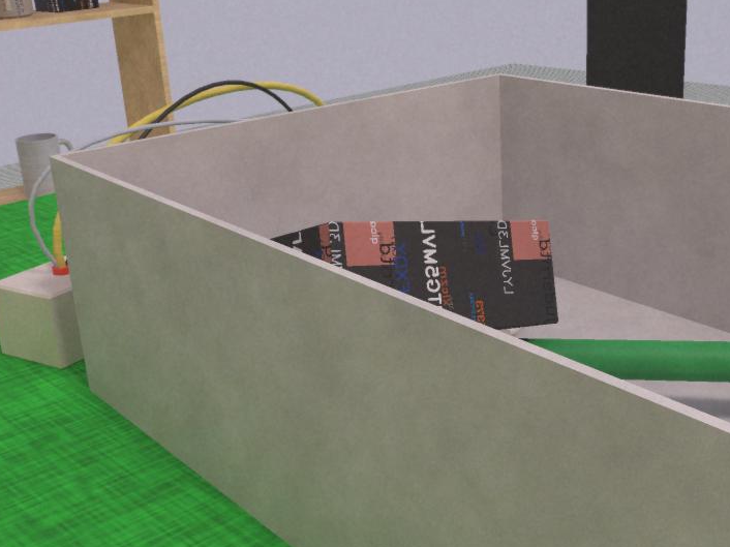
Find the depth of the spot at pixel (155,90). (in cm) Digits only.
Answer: 195.9
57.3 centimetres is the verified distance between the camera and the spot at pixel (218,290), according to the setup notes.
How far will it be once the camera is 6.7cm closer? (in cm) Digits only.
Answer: 50.6
